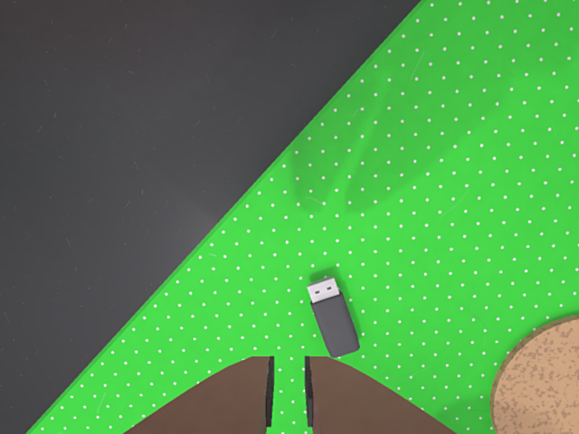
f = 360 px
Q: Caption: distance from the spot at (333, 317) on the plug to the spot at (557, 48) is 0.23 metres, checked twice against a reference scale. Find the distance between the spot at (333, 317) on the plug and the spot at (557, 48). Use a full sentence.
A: Taking depth into account, the spot at (333, 317) on the plug and the spot at (557, 48) are 0.23 metres apart.
